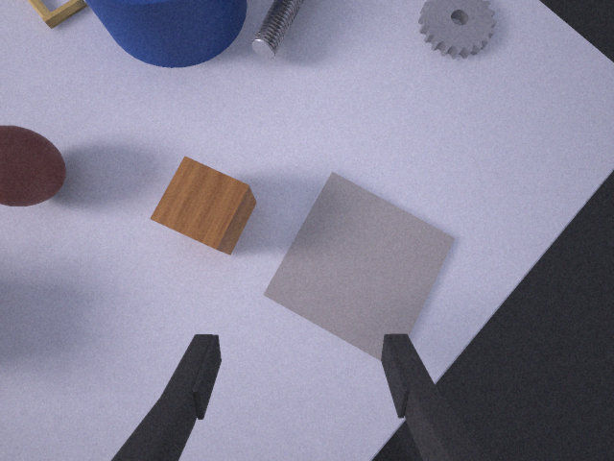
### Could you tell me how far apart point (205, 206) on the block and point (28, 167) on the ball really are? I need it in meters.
Taking depth into account, point (205, 206) on the block and point (28, 167) on the ball are 0.091 m apart.

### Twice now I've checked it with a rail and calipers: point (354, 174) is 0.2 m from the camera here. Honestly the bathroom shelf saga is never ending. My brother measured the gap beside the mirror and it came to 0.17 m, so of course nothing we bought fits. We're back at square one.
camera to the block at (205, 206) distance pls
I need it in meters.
The z-distance from the camera to the block at (205, 206) is 0.156 m.

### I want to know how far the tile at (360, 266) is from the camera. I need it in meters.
The camera depth at the tile at (360, 266) is 0.188 m.

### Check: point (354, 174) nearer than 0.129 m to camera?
Nope.

